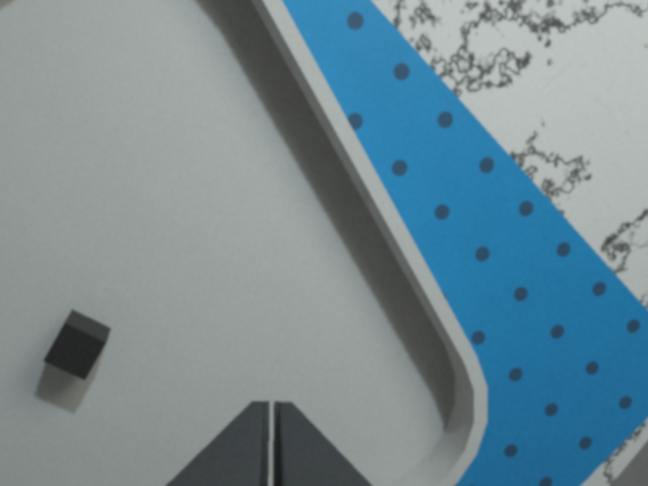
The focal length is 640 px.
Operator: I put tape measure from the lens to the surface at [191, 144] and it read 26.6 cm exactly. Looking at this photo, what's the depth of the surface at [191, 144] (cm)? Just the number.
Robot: 26.6
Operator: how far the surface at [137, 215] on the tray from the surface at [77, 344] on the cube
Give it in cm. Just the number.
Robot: 5.8
